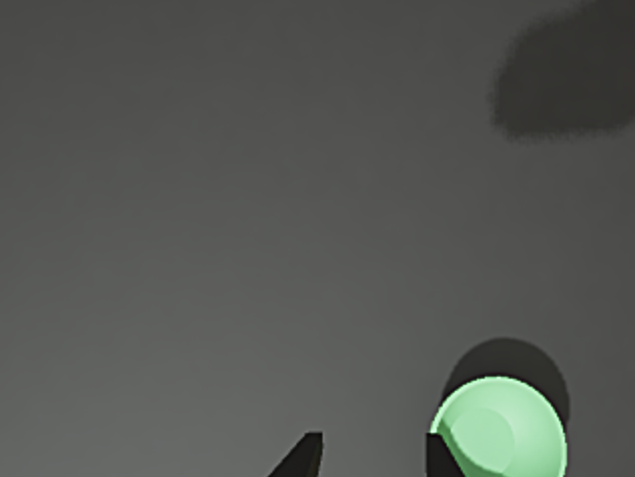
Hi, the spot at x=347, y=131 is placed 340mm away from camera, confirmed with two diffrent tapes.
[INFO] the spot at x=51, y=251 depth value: 320mm
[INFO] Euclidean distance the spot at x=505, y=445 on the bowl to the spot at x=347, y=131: 208mm
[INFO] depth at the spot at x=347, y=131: 340mm
